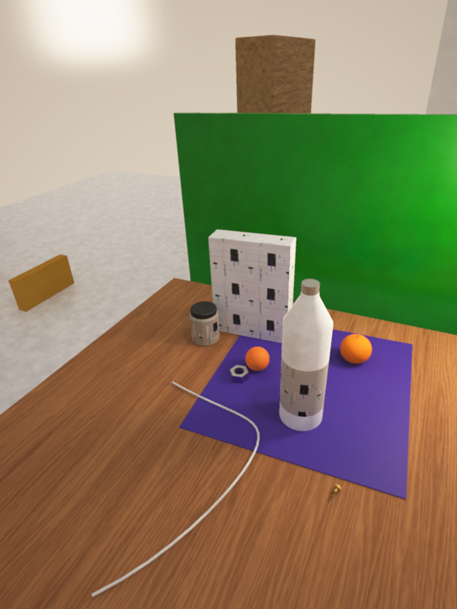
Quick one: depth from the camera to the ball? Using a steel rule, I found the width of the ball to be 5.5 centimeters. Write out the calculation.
True span = 5.5 cm, as given
Opposite edges: (249, 350), (265, 367)
Span in the image = √((265 - 249)² + (367 - 350)²) = 23 px
Focal length ≈ 400 px
Distance = focal length × true span / span in the image = 400 × 5.5 / 23 = 95.7 cm
